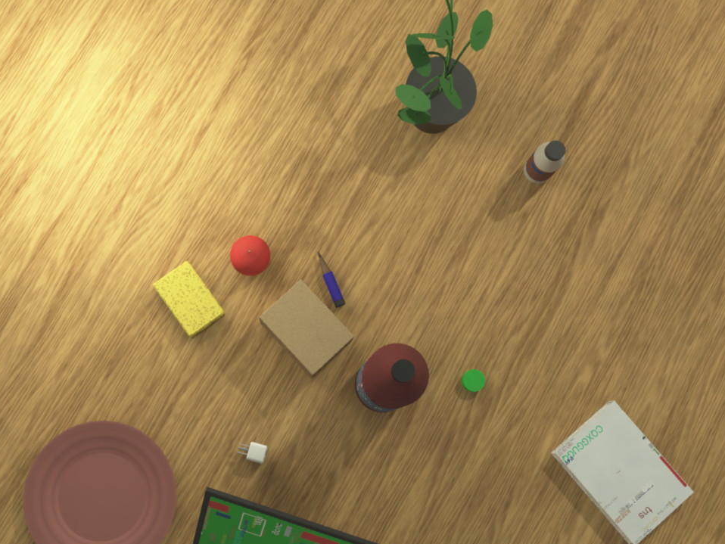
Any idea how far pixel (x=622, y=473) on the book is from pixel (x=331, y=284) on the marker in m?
0.54 m
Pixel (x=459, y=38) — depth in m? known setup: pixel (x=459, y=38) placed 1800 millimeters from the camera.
1.8 m
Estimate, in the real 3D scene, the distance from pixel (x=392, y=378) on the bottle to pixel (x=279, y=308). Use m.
0.29 m
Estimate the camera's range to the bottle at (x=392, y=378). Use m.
1.4 m
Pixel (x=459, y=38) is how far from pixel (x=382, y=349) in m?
0.63 m
